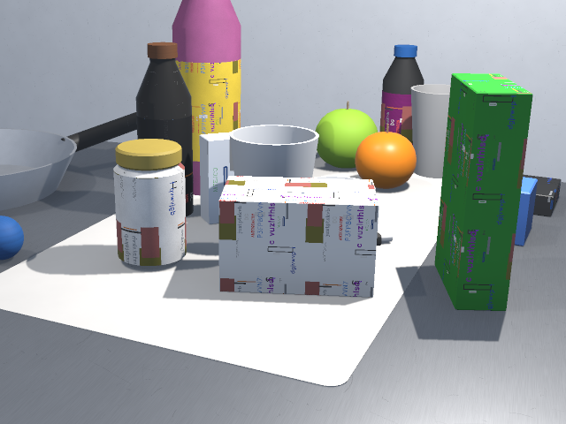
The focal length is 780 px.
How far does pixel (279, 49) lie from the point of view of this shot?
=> 138.2 centimeters
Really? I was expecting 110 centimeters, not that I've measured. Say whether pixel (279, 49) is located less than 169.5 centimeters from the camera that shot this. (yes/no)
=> Yes
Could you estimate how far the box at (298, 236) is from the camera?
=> 61.8 centimeters
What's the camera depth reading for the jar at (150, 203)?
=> 65.1 centimeters
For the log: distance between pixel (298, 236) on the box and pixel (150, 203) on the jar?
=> 13.1 centimeters
